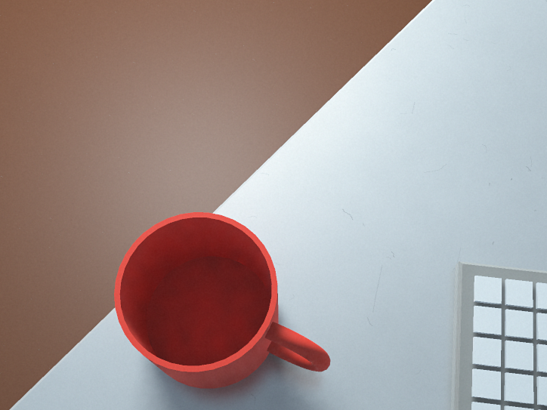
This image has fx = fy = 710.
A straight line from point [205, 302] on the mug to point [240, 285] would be 2.4 centimetres long.
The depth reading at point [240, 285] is 44.9 centimetres.
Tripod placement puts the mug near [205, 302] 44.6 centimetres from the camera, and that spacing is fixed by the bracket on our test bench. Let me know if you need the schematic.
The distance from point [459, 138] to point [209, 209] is 82.4 centimetres.
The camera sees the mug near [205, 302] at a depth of 44.6 centimetres.
